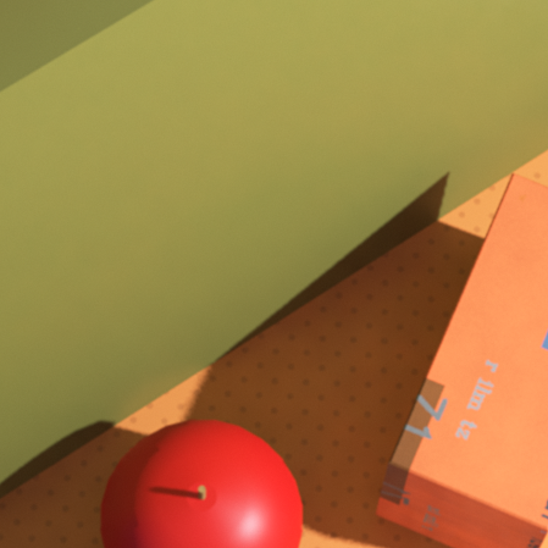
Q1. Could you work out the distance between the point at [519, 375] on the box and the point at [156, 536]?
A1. about 14.2 centimetres

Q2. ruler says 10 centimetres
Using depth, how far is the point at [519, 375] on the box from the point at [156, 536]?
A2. 10 centimetres

